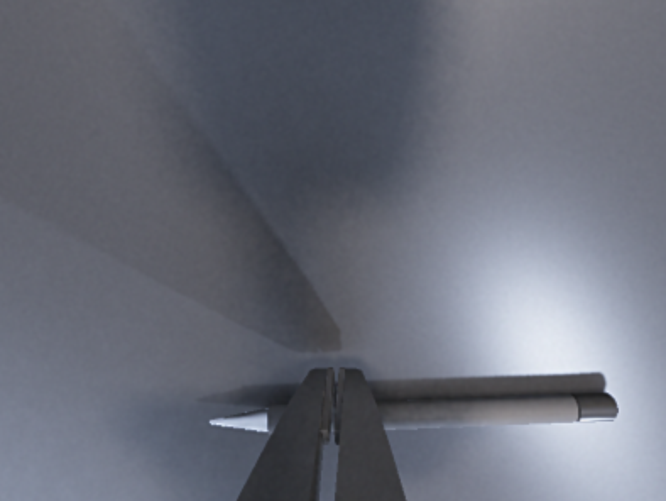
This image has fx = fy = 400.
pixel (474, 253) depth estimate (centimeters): 9
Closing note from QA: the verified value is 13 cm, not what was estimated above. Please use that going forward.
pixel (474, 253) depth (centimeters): 13
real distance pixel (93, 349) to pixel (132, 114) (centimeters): 10
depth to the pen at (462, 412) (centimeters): 17
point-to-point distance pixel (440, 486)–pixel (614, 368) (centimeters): 14
